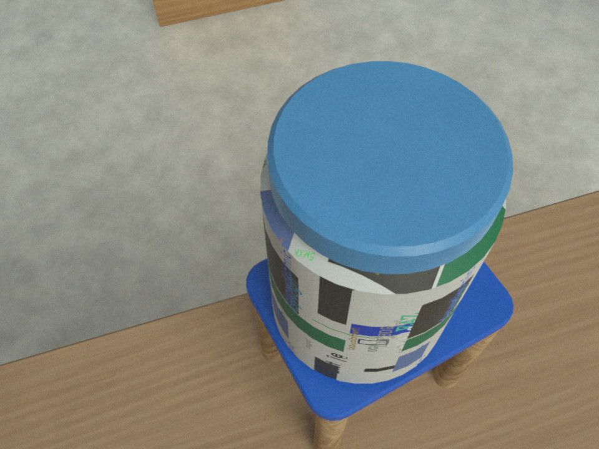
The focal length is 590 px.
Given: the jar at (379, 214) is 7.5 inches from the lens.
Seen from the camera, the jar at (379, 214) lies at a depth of 7.5 inches.
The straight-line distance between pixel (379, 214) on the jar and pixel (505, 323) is 6.6 inches.
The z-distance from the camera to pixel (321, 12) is 66.4 inches.
